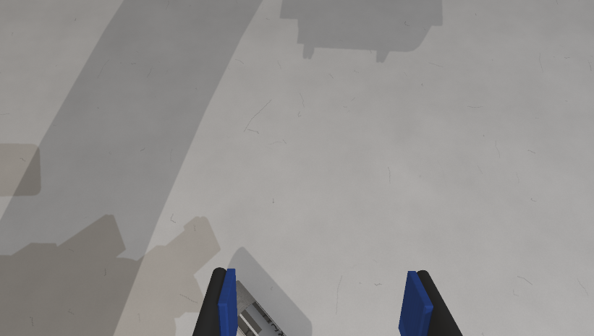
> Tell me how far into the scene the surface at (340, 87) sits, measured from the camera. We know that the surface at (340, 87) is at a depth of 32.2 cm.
32.2 cm
